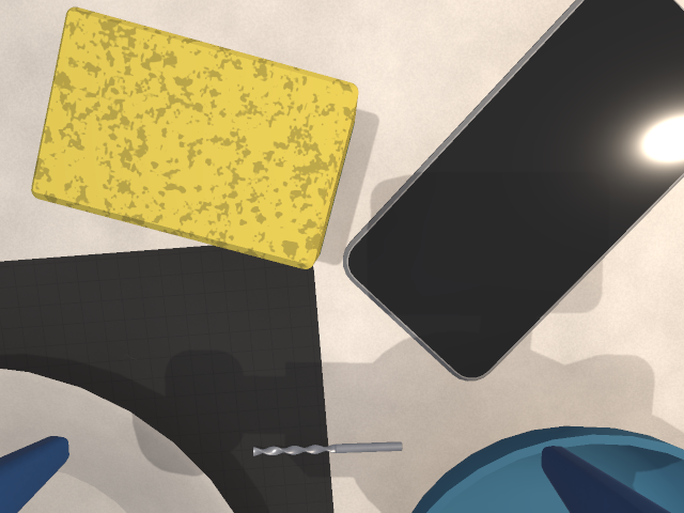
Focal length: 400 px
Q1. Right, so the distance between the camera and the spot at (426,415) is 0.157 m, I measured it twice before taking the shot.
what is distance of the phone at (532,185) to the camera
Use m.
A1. The depth is 0.142 m.

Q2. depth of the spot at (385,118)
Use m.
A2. That's 0.148 m.

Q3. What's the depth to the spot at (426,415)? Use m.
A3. 0.157 m.

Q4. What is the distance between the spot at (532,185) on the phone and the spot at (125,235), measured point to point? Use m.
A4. I get 0.149 m.

